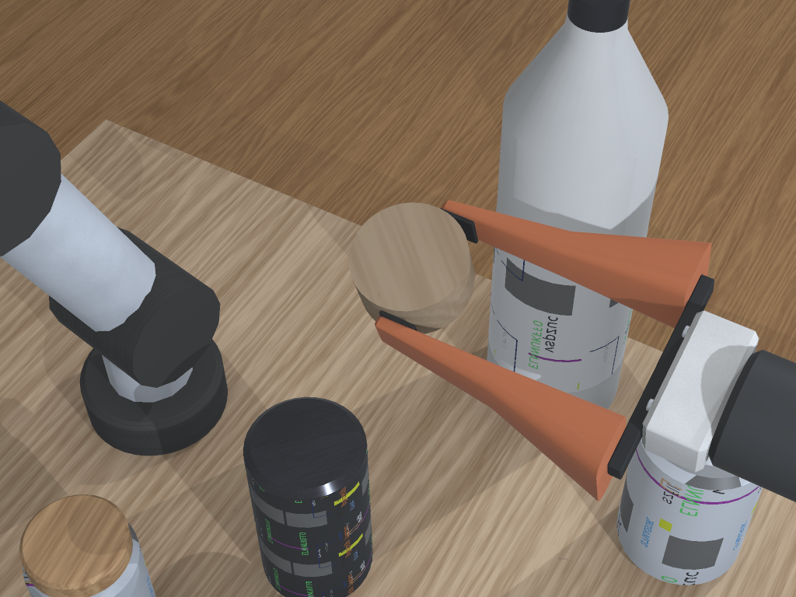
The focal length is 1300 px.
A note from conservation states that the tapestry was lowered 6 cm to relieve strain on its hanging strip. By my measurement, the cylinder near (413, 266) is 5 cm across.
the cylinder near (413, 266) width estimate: 5 cm.
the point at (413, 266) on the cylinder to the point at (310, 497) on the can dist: 18.4 cm.
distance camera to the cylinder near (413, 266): 54.9 cm.
